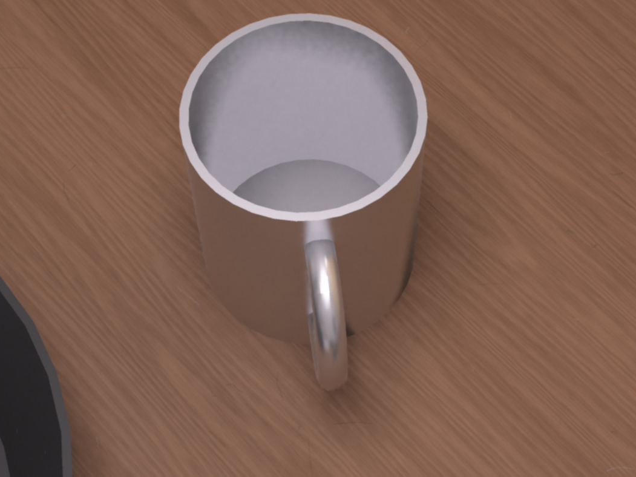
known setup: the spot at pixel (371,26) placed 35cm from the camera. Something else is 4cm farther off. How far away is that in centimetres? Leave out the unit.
39
